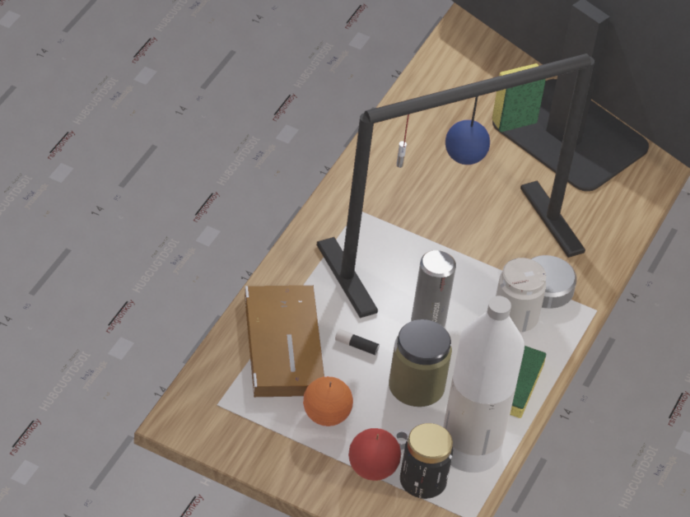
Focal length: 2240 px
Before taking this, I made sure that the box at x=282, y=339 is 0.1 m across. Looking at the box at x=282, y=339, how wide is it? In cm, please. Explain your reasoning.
Real size ~ 10.0 cm (your figure)
So the width is 10.0 cm.
